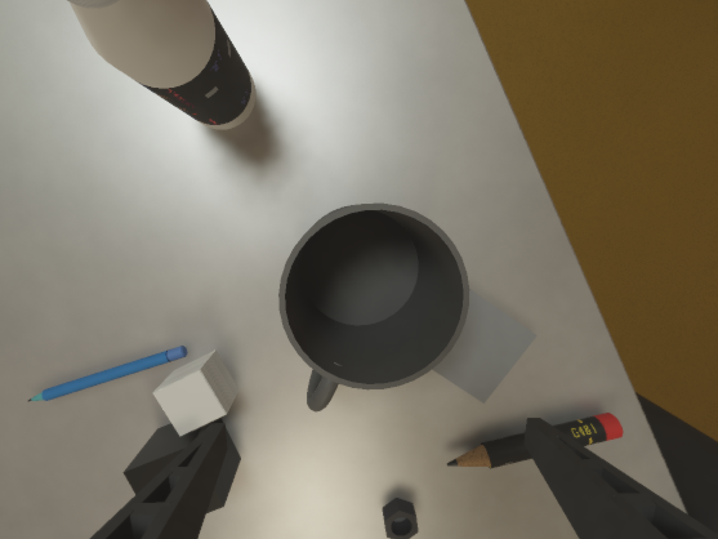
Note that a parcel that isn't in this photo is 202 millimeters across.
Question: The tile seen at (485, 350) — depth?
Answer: About 288 millimeters.

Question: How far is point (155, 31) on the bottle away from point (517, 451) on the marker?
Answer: About 336 millimeters.

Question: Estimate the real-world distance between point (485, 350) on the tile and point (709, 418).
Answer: About 1566 millimeters.

